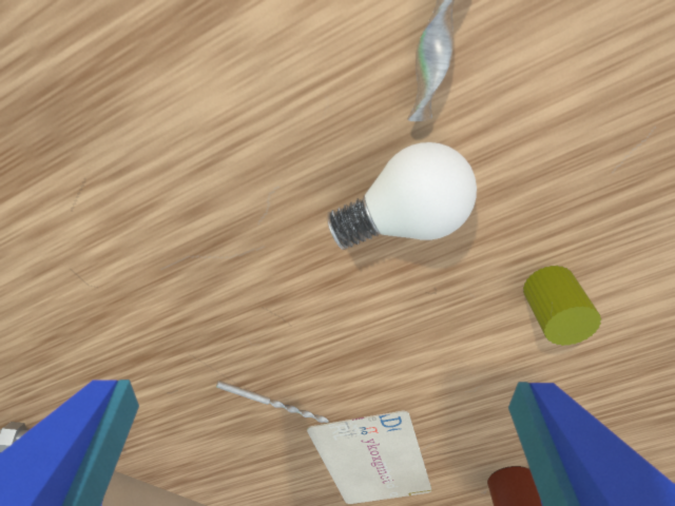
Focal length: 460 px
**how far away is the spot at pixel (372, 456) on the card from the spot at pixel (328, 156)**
182 mm.

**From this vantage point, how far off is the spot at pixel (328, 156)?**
151 mm.

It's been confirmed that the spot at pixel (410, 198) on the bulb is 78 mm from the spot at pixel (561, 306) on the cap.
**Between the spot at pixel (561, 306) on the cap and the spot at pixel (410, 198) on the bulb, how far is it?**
78 mm.

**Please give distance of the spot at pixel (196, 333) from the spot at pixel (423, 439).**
140 mm.

